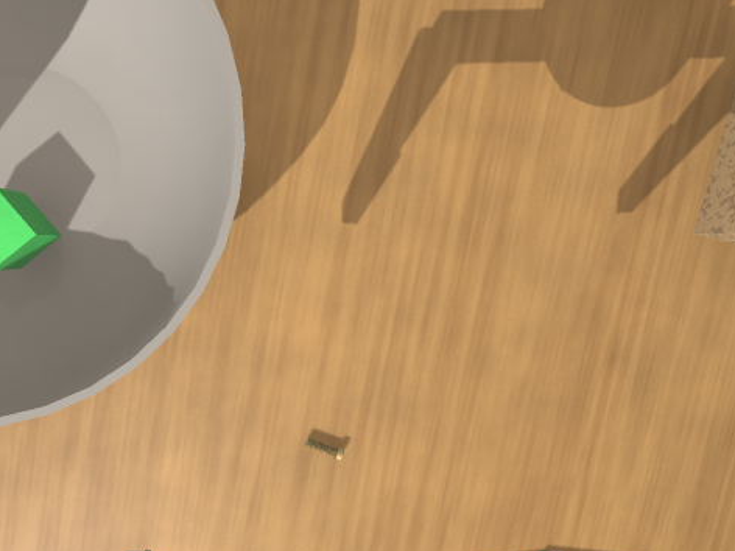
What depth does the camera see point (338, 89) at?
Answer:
Around 9 in.
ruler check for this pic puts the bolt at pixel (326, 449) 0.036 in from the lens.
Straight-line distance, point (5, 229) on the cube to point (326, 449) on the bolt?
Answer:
Around 6.3 in.
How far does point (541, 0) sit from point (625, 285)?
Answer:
Around 5.3 in.
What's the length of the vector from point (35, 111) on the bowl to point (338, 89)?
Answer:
Around 5 in.
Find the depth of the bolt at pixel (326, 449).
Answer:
0.036 in can't be right. It looks like about 9.1 in.
